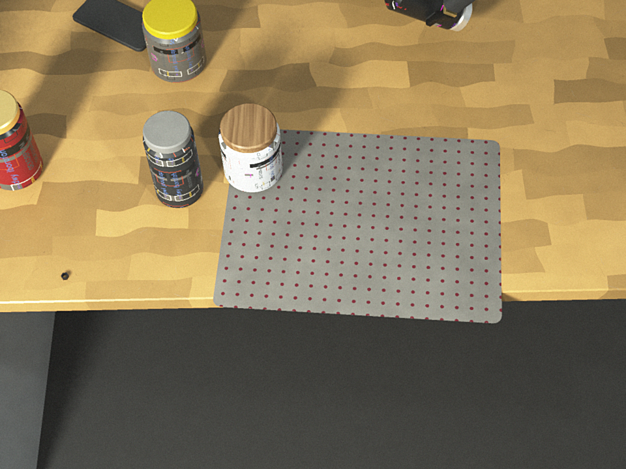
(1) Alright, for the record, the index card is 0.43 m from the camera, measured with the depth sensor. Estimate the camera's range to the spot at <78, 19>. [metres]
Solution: 1.81 m
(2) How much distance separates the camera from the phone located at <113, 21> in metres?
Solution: 1.8 m
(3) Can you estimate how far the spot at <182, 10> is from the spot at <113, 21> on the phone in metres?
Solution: 0.19 m
